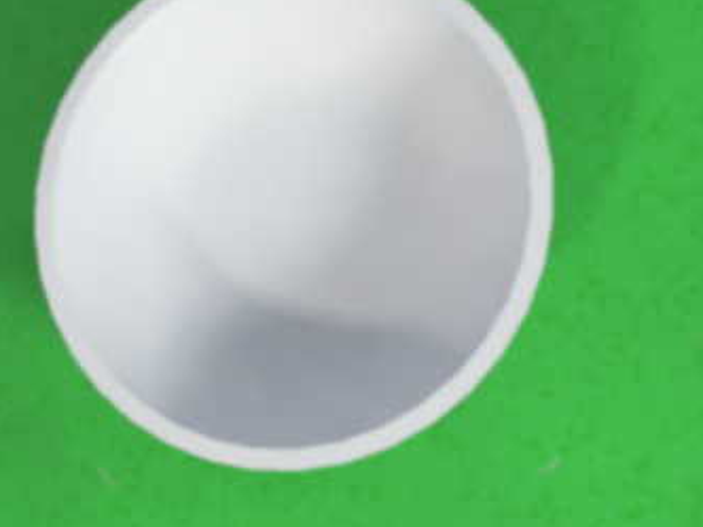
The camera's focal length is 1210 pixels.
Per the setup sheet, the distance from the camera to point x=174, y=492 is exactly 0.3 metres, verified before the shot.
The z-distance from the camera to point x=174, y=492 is 0.3 metres.
